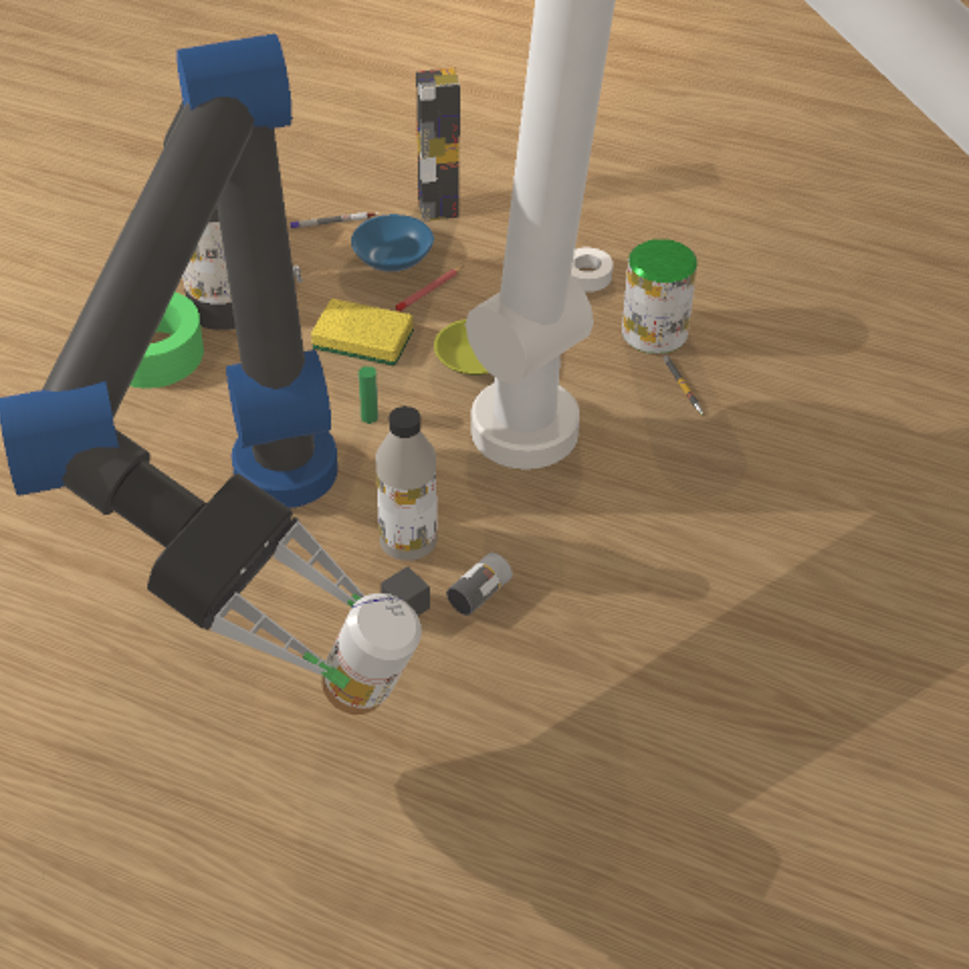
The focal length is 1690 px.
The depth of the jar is 1.3 metres.
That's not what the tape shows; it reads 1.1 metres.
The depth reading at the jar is 1.1 metres.
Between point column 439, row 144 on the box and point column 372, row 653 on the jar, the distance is 0.7 metres.
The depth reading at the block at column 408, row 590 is 1.3 metres.
